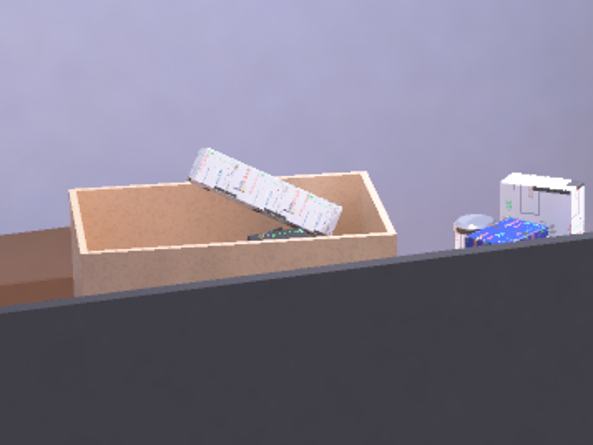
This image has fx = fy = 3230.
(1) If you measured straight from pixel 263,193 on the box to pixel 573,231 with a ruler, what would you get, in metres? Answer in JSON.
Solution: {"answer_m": 0.39}
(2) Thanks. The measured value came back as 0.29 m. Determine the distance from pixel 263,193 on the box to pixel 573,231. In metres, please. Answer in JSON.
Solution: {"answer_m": 0.29}
